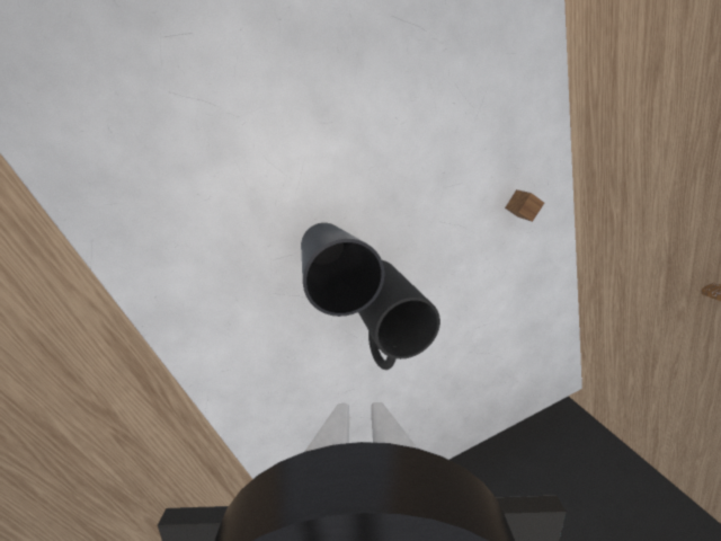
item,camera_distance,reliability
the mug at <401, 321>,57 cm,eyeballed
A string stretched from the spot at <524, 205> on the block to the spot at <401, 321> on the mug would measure 19.9 cm.
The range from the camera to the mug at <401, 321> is 38.5 cm.
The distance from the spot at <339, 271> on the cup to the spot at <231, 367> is 17.6 cm.
